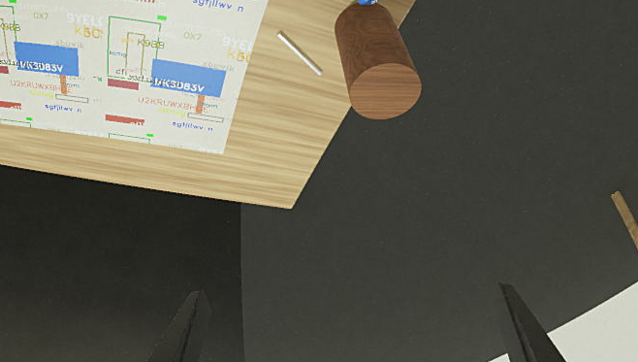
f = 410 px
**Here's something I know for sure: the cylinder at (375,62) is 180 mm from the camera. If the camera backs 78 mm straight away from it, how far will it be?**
It works out to 258 mm.

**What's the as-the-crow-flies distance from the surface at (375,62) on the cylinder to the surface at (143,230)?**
500 mm

